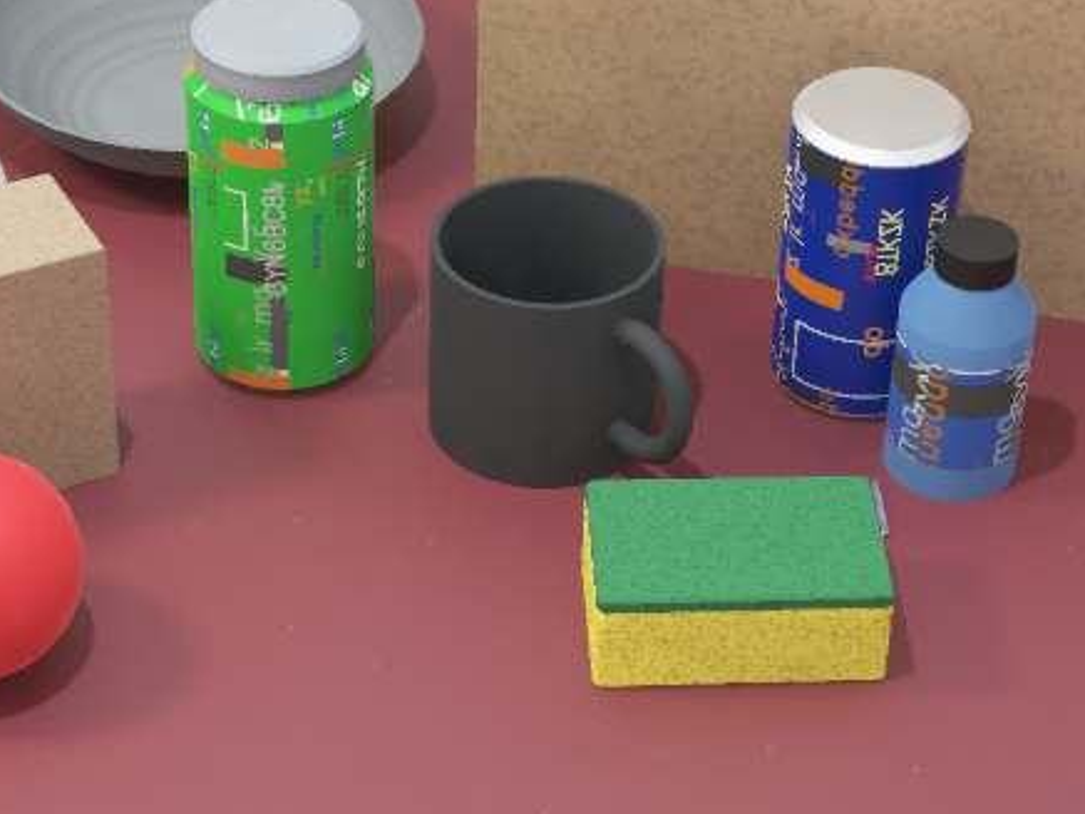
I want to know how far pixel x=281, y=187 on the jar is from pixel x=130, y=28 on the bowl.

27.9 centimetres

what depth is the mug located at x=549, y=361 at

111.2 centimetres

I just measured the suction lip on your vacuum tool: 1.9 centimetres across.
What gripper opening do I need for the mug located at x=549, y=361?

8.6 centimetres

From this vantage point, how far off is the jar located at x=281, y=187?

111.9 centimetres

